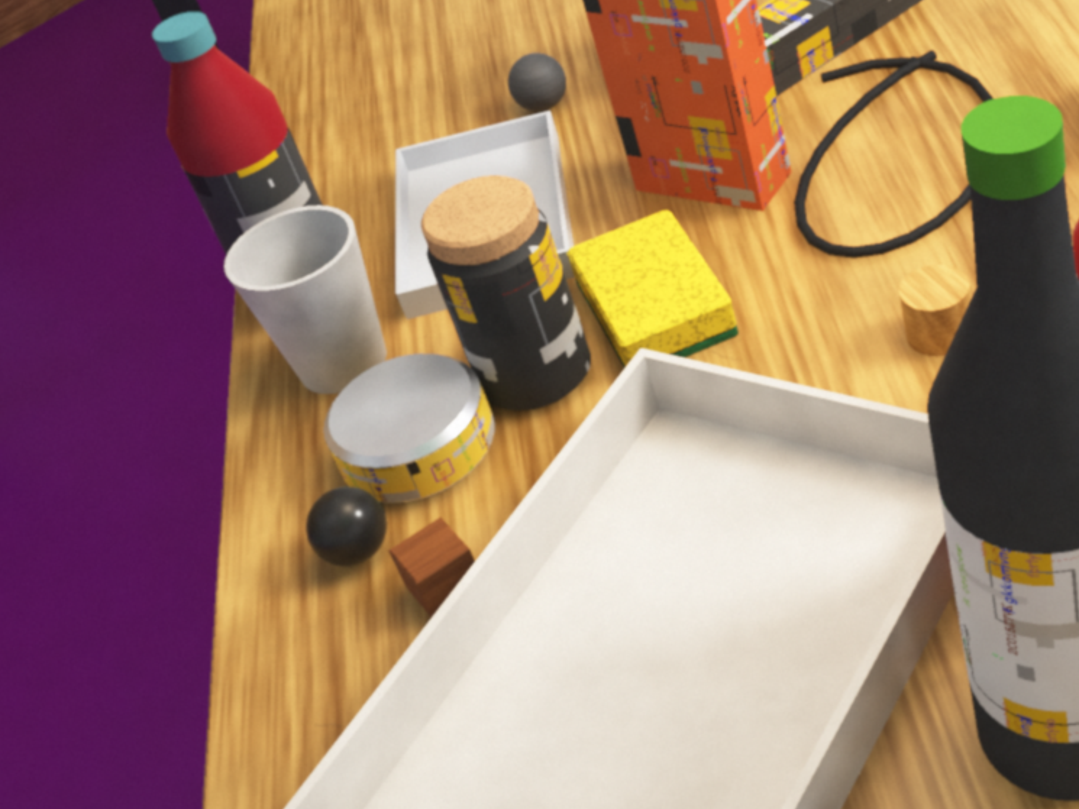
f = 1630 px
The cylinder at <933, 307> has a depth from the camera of 841 mm.
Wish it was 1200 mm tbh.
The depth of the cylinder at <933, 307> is 841 mm.
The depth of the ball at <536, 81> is 1091 mm.
